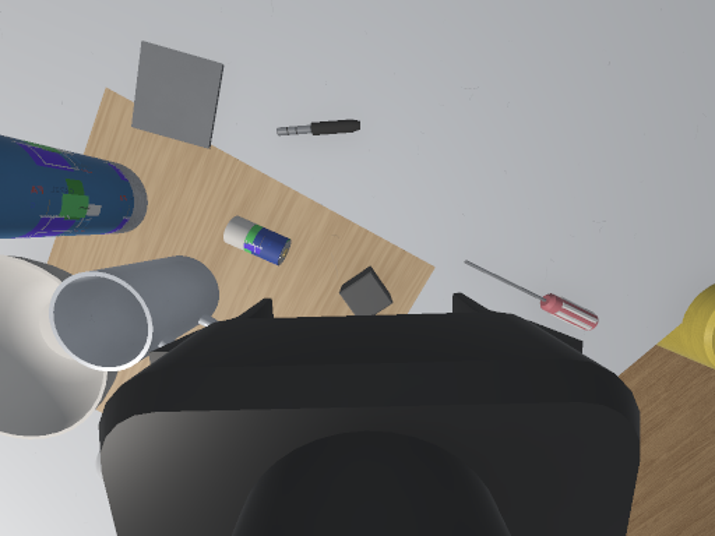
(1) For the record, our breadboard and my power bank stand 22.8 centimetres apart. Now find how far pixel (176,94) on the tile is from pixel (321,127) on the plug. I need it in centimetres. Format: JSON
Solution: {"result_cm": 12.8}
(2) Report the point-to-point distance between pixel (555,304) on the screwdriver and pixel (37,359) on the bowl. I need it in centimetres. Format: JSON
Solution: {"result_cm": 49.7}
